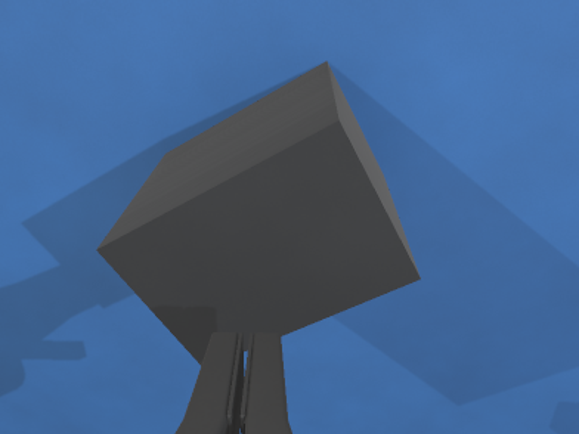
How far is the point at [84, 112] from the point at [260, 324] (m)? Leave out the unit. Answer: 0.12
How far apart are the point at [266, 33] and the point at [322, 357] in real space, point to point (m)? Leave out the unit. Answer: 0.171
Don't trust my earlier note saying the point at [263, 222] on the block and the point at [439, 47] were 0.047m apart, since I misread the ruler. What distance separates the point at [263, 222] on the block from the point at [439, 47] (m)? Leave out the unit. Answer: 0.106
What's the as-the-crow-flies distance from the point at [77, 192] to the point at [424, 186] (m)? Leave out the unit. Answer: 0.157
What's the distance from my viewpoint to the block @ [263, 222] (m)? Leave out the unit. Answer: 0.131
